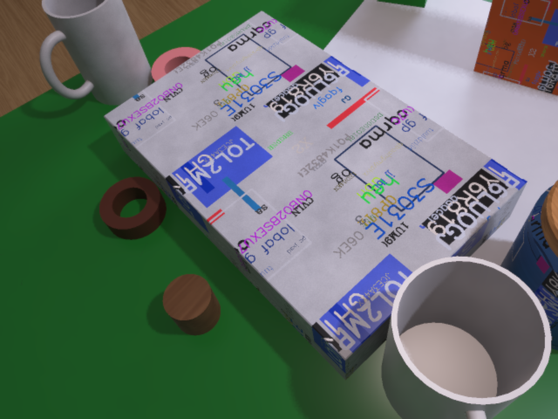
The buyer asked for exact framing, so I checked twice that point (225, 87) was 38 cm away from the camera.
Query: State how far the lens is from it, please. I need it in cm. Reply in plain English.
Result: According to the information above, 38 cm.
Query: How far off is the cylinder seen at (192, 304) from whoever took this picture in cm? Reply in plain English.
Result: It's 30.8 cm away.
